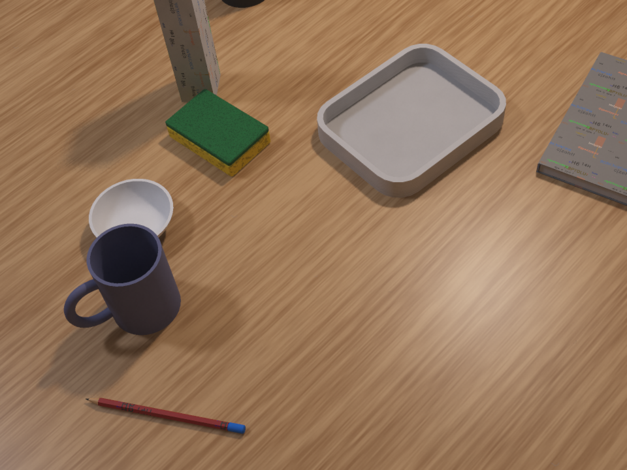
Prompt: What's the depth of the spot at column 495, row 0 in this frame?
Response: It's roughly 104.7 cm from the lens.

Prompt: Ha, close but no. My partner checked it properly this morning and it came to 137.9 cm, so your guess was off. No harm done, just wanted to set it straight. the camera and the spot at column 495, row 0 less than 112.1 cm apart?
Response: no

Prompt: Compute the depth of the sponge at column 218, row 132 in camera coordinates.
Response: Depth: 121.6 cm.

